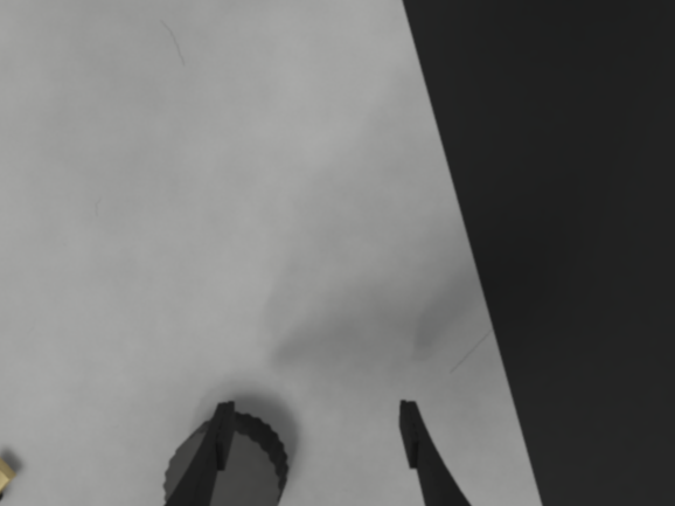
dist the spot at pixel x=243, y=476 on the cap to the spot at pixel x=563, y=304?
Around 14 cm.
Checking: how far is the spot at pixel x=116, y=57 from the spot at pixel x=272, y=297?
I get 12.4 cm.
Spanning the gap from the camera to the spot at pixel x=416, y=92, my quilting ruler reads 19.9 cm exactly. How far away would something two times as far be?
It works out to 39.8 cm.
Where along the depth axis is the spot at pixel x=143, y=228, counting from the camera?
That's 20.5 cm.
